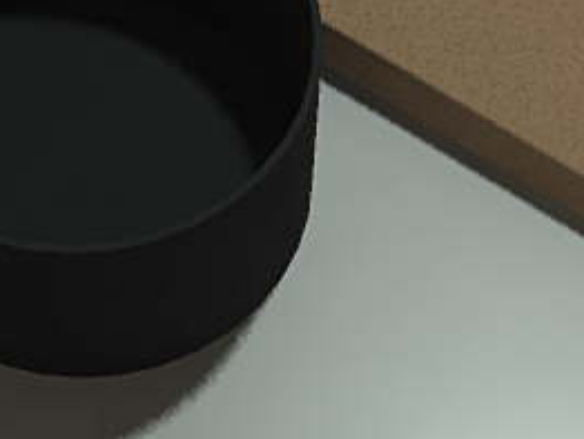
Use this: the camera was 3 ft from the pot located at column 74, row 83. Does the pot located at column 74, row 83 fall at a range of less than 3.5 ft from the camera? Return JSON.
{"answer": true}
